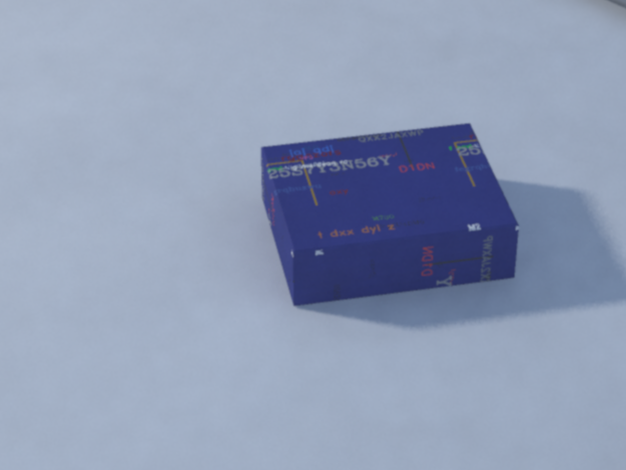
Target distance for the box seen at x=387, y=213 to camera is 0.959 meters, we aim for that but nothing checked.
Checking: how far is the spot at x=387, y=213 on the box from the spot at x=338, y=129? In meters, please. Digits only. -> 0.101
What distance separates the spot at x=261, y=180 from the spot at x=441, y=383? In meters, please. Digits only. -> 0.129
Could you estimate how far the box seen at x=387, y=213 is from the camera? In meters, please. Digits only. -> 0.665
